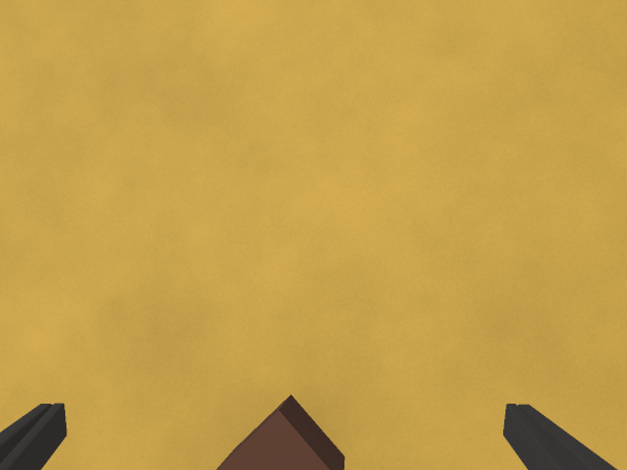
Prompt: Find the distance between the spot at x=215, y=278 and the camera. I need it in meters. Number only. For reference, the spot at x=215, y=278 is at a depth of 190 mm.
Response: 0.19

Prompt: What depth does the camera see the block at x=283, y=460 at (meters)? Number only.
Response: 0.148

